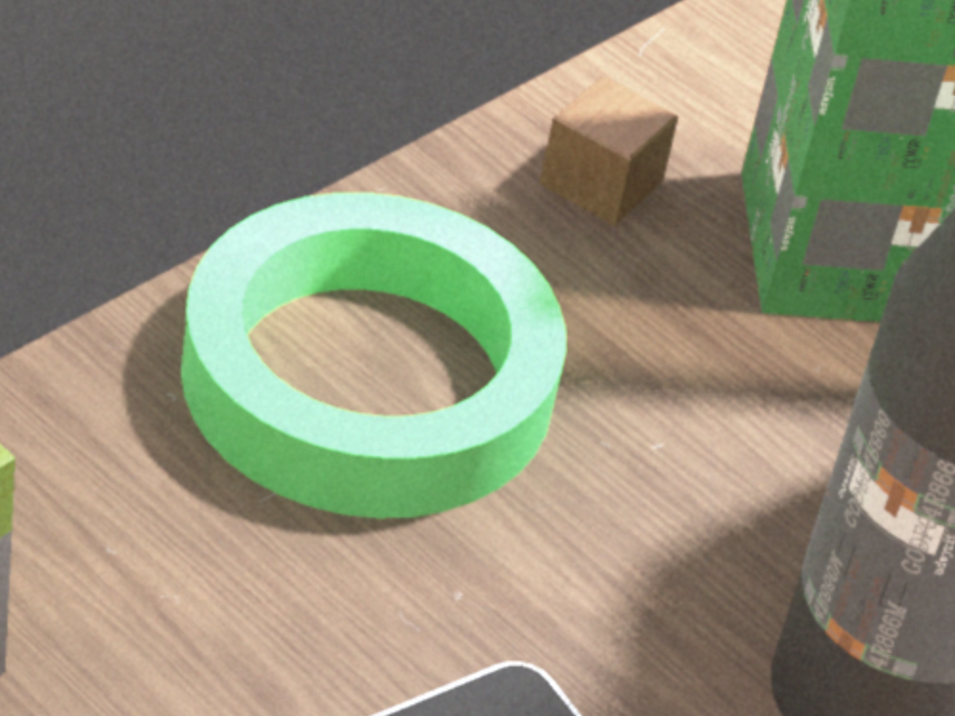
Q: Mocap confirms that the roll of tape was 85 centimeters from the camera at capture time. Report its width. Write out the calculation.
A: Distance ≈ 85.0 cm, as given
Opposite edges: (186, 335), (558, 376)
Apparent size = √((558 − 186)² + (376 − 335)²) = 374 px
Focal length ≈ 3100 px
Actual size = distance × apparent size / focal length = 85.0 × 374 / 3100 = 10.3 cm
